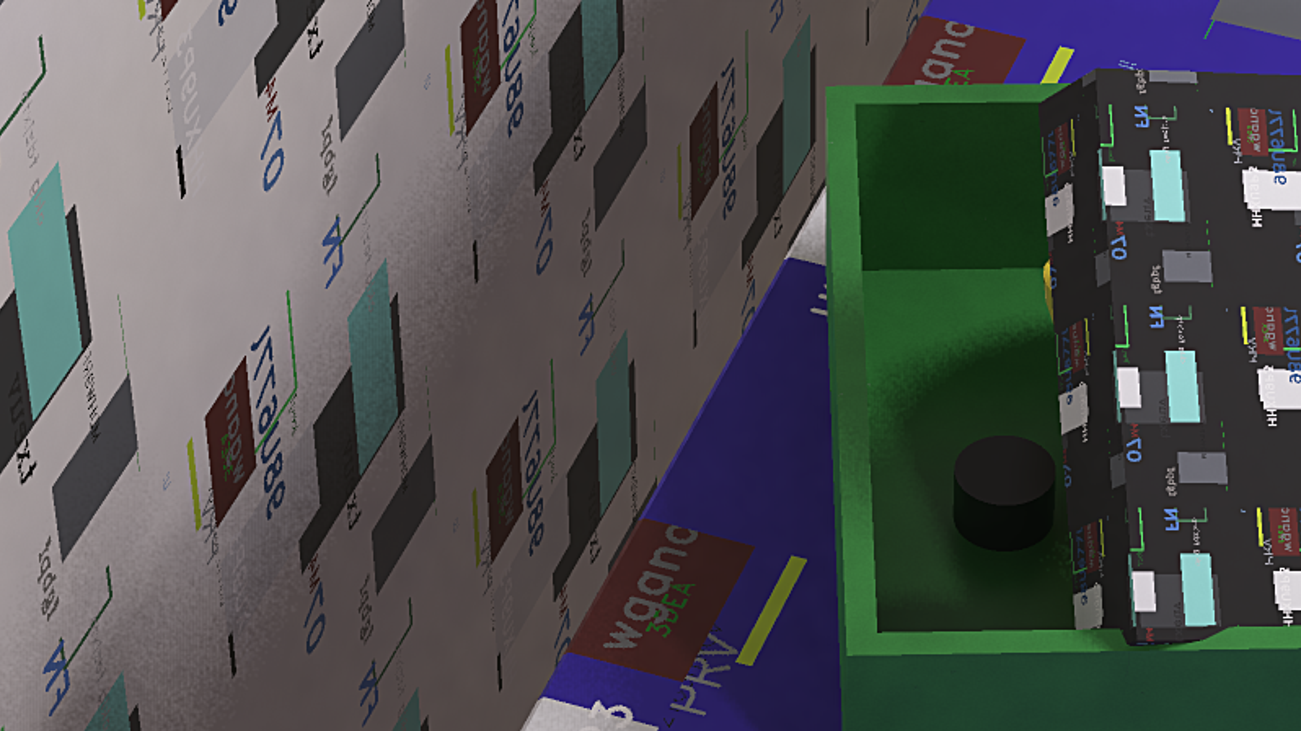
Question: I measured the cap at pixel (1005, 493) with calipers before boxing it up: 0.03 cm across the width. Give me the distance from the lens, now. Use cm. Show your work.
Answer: 0.03 cm can't be right, so I'll go by the picture.
True span ≈ 3.1 cm
Opposite edges: (954, 493), (1054, 493)
Span in pixels = 1054 - 954 = 100 px
Focal length ≈ 5510 px
Depth = focal length · true span / span in pixels = 5510 · 3.1 / 100 = 170.8 cm
